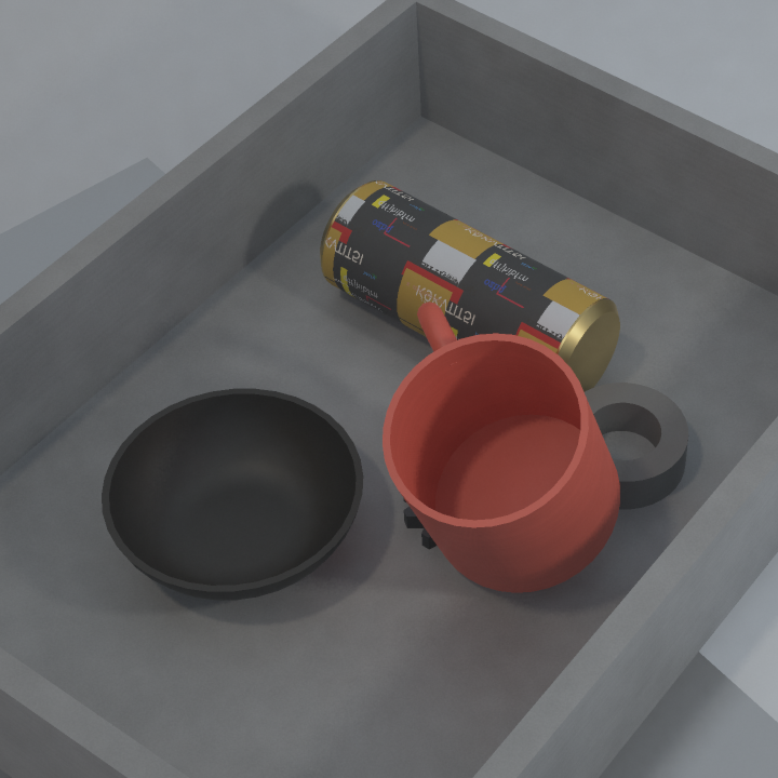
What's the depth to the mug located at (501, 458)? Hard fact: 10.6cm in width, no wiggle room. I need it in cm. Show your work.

Actual size ≈ 10.6 cm, as given
Edge pixels: (385, 417), (619, 505)
Size in the image = √((619 − 385)² + (505 − 417)²) = 250 px
Focal length ≈ 1970 px
Depth = focal length × actual size / size in the image = 1970 × 10.6 / 250 = 83.5 cm
